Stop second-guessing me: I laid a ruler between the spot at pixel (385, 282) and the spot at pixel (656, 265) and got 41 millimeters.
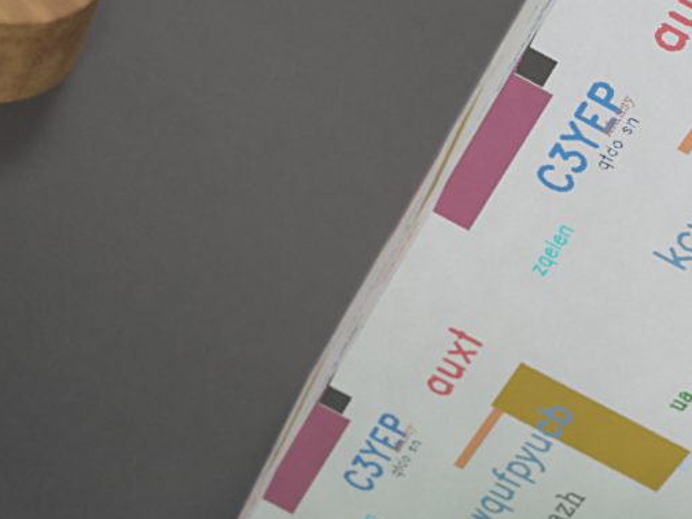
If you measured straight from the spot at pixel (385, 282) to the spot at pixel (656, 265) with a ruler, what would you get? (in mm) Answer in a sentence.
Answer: The Euclidean distance from the spot at pixel (385, 282) to the spot at pixel (656, 265) measures 41 millimeters.
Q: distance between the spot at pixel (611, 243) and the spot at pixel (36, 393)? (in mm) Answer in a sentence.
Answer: The spot at pixel (611, 243) and the spot at pixel (36, 393) are 129 millimeters apart.
